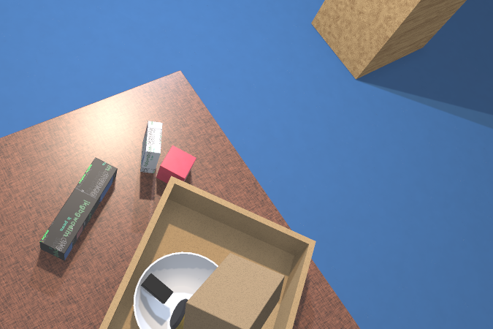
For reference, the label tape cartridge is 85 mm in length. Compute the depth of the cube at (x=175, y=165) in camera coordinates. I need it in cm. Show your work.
True span ≈ 5.3 cm
Opposite edges: (163, 160), (188, 174)
Span in the image = √((188 − 163)² + (174 − 160)²) = 29 px
Focal length ≈ 510 px
Depth = focal length × true span / span in the image = 510 × 5.3 / 29 = 93.2 cm
